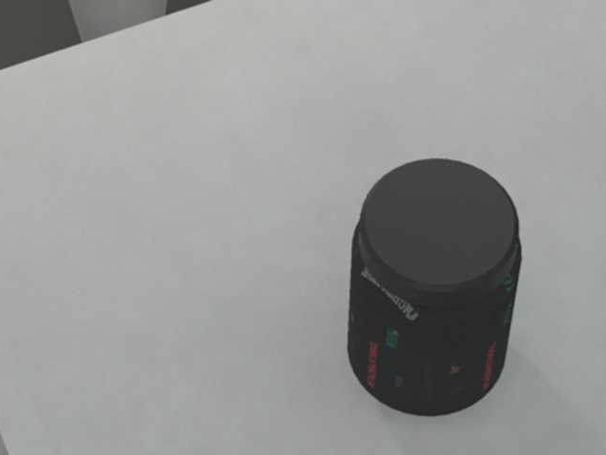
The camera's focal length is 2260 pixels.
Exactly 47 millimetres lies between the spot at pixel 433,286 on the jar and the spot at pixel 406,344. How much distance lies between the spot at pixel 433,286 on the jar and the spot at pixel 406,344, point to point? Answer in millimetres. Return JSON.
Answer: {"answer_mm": 47}
